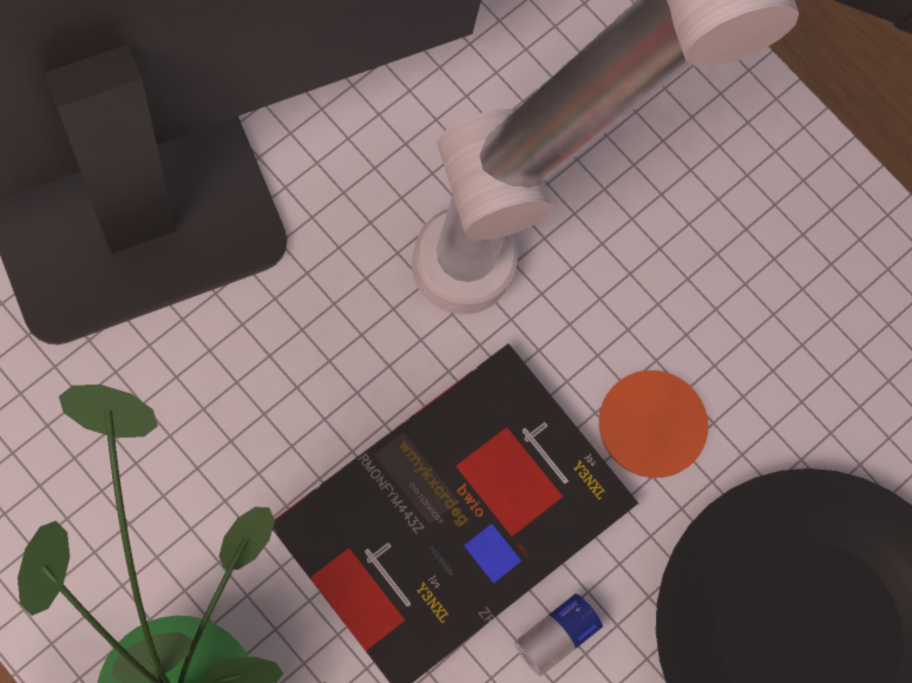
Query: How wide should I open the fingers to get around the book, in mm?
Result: 162 millimetres.
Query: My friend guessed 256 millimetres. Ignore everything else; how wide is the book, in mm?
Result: 162 millimetres.
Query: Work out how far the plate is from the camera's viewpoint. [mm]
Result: 1112 millimetres.
